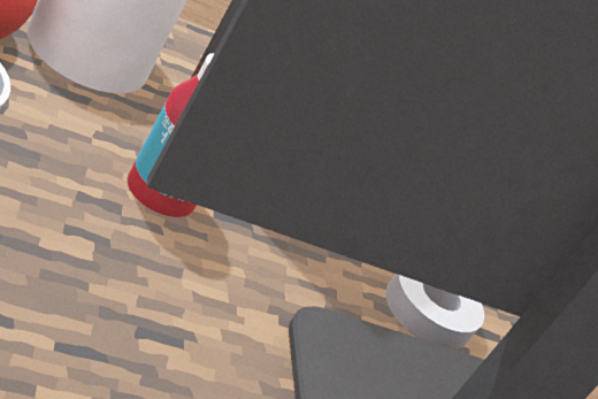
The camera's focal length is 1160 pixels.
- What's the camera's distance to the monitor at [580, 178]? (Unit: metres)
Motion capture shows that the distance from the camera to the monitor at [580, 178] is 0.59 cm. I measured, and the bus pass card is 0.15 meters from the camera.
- It looks closer to 0.589 meters, so I'd double-check that 0.59 cm.
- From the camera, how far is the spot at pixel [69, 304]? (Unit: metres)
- 0.658 meters
